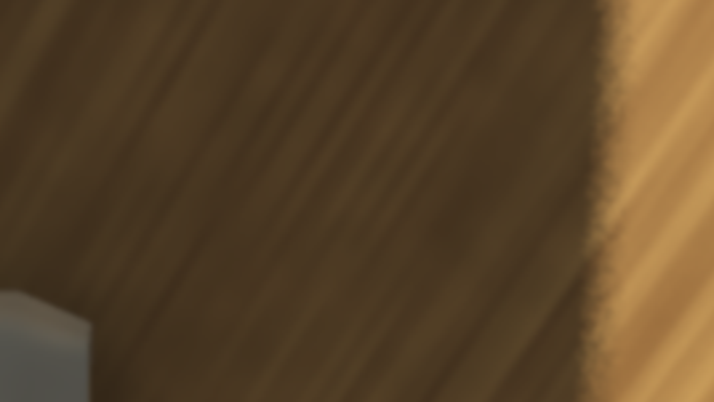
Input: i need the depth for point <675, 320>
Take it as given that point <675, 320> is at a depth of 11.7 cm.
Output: 11.7 cm
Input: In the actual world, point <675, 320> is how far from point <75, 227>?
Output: ~5.3 cm
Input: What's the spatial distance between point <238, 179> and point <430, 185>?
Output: ~1.6 cm
